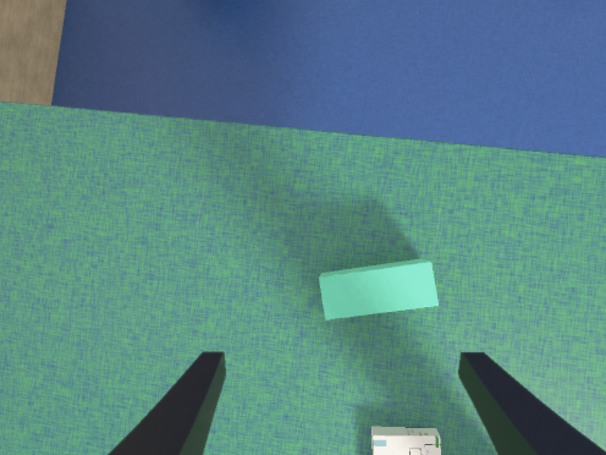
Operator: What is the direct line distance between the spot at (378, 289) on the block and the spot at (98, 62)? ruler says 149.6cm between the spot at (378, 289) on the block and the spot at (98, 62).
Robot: 149.6cm.
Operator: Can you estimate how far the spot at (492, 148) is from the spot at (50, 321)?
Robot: 60.6cm.
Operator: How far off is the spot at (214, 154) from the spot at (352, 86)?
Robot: 95.2cm.
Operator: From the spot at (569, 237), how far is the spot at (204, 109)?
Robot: 122.5cm.
